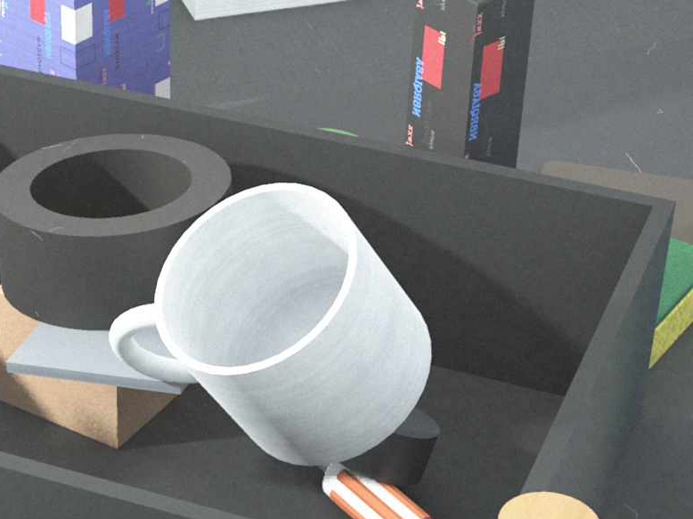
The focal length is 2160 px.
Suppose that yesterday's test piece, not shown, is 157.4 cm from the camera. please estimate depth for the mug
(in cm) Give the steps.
True size ≈ 11.8 cm
Opposite edges: (179, 241), (403, 419)
Size in the image = √((403 − 179)² + (419 − 241)²) = 286 px
Depth = focal length × true size ÷ size in the image = 2160 × 11.8 ÷ 286 = 89.1 cm
